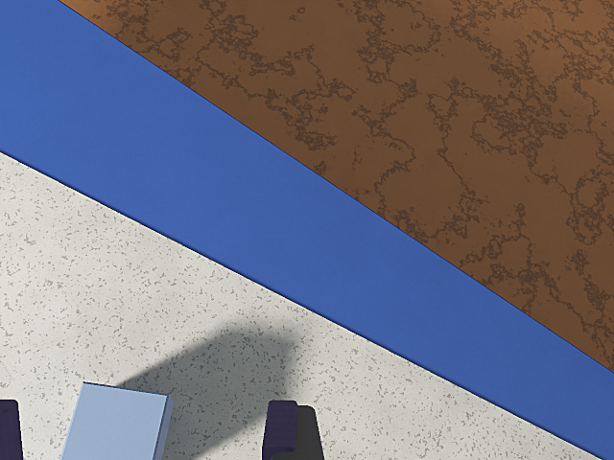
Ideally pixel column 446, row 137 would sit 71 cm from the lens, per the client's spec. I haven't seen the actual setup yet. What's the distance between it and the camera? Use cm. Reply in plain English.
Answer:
That's 146 cm.
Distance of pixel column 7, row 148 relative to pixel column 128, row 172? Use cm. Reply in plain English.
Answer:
That's roughly 7 cm.
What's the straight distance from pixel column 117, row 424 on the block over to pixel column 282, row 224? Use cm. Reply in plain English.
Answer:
Somewhere around 15 cm.
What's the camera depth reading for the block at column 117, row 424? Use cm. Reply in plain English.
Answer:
Depth: 21 cm.
